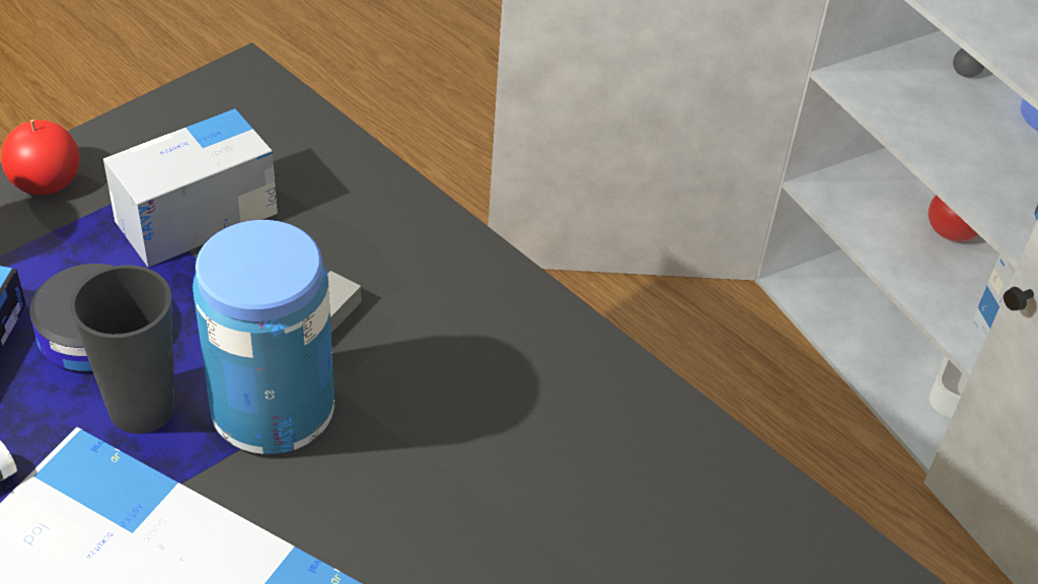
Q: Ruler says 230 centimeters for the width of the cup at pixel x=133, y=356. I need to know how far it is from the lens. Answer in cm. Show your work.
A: 230 centimeters can't be right, so I'll go by the picture.
Actual size ≈ 5.8 cm
Endpoints: (90, 364), (171, 333)
Size in pixels = √((171 - 90)² + (364 - 333)²) = 87 px
Focal length ≈ 1470 px
Depth = focal length · actual size / size in pixels = 1470 · 5.8 / 87 = 98.0 cm
